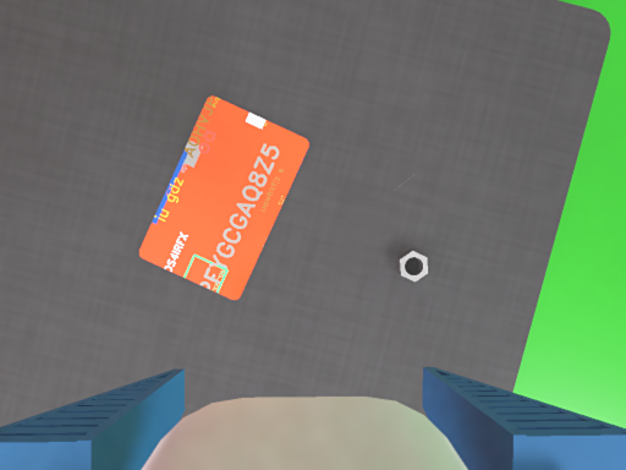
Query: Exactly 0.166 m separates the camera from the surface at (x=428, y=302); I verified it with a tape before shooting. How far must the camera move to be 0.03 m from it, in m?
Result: 0.136
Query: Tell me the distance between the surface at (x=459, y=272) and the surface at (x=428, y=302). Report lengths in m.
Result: 0.017
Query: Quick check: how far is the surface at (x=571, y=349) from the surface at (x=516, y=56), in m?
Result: 0.12
